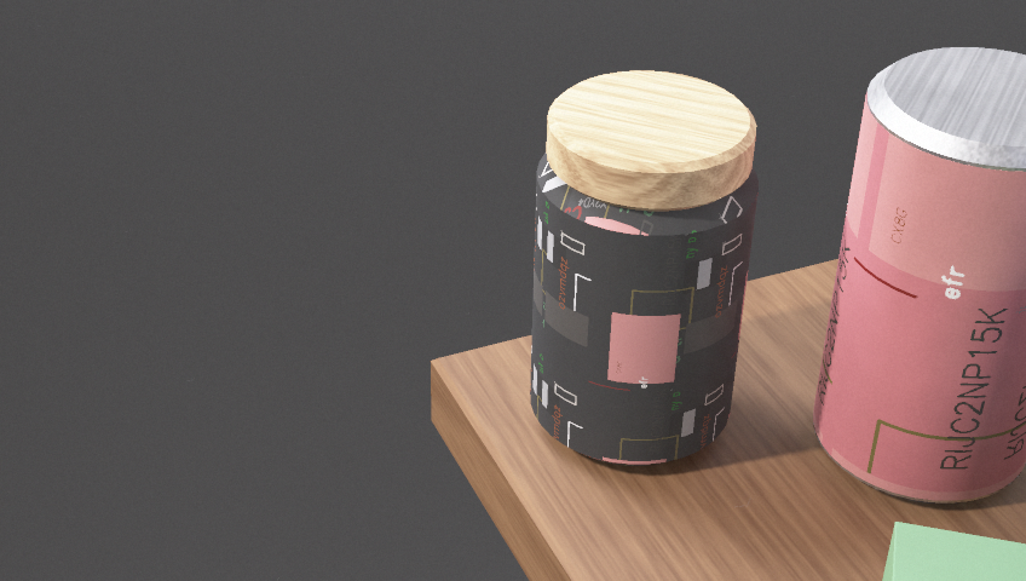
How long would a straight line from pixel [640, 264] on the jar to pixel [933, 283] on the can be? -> approximately 7.9 centimetres
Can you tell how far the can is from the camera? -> approximately 40.6 centimetres
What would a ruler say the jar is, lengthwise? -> approximately 11.7 centimetres
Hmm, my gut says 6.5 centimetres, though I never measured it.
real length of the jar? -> approximately 11.7 centimetres
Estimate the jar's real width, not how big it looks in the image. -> approximately 6.1 centimetres
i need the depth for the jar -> approximately 41.4 centimetres
